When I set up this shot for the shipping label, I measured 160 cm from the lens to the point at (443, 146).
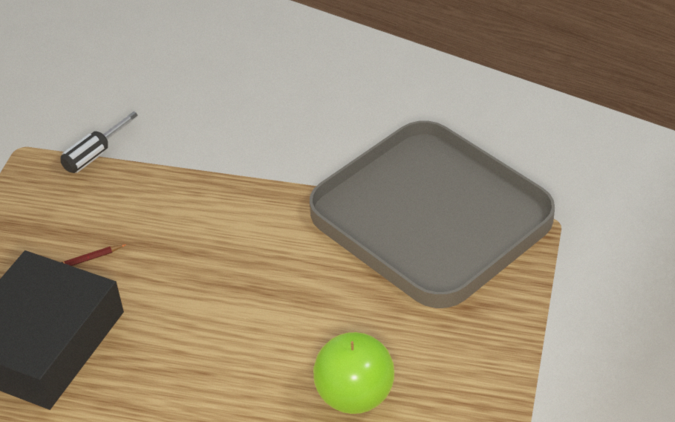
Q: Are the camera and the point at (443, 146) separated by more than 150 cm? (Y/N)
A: Y
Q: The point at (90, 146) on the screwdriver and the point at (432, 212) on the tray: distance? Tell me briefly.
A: I get 43 cm.
